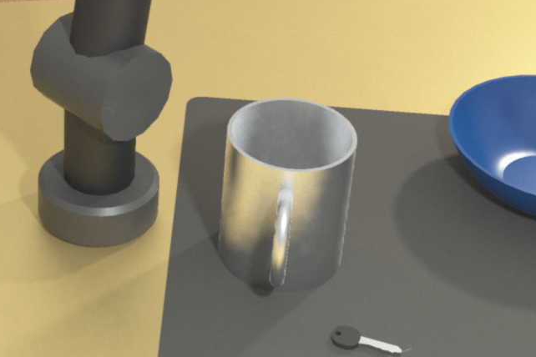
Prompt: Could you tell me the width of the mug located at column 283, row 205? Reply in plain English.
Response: In reality, the mug located at column 283, row 205 is 3.3 inches wide.

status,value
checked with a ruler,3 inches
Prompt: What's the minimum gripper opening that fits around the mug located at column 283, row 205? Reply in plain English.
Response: For the mug located at column 283, row 205, the width is 3 inches.

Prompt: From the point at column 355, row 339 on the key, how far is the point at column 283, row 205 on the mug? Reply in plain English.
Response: Going straight from the point at column 355, row 339 on the key to the point at column 283, row 205 on the mug covers 3.7 inches.

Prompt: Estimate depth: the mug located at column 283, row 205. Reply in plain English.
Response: Seen from the camera, the mug located at column 283, row 205 lies at a depth of 33.6 inches.

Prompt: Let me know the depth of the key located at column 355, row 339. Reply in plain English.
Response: The distance between the lens and the key located at column 355, row 339 is 34.3 inches.

